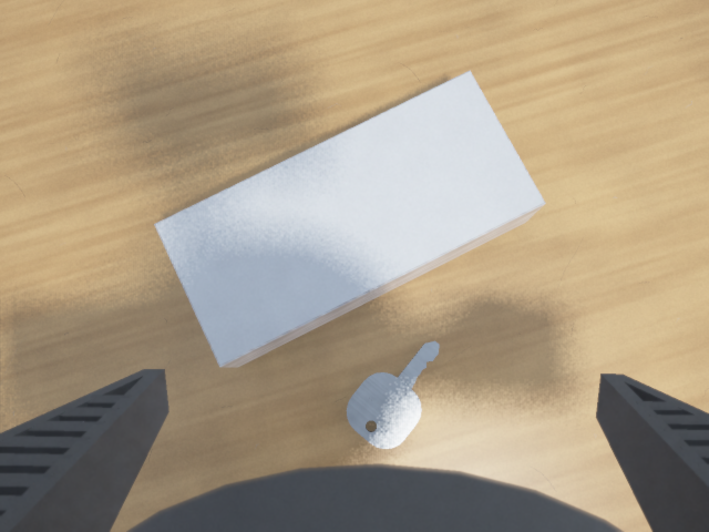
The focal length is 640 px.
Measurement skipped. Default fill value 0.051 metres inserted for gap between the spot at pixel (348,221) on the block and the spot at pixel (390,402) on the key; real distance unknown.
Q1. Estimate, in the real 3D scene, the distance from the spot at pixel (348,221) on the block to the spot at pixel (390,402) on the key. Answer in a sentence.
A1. Taking depth into account, the spot at pixel (348,221) on the block and the spot at pixel (390,402) on the key are 0.066 metres apart.

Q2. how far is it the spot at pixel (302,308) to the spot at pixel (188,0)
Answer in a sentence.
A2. Measured point to point, the spot at pixel (302,308) and the spot at pixel (188,0) are 0.139 metres apart.

